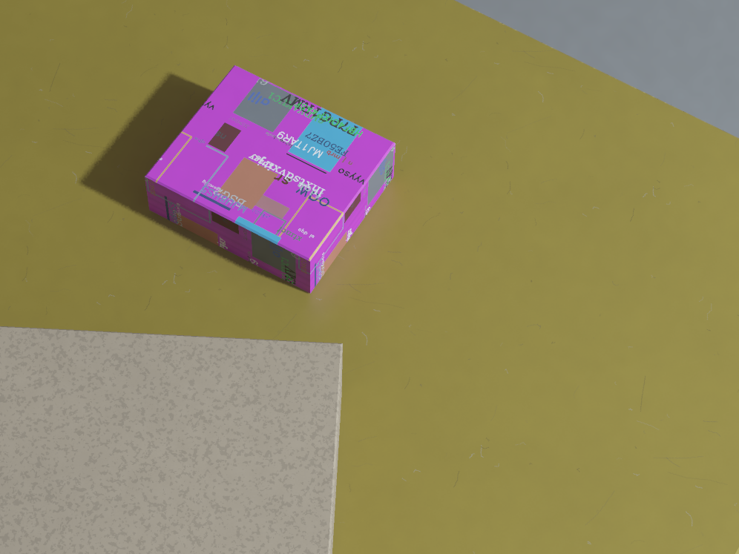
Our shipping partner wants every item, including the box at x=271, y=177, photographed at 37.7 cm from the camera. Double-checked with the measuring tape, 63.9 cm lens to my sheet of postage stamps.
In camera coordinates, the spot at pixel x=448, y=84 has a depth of 86.1 cm.
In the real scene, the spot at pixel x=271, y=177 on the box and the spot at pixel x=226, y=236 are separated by 3.3 cm, point to point.
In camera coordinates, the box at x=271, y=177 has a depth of 79.5 cm.
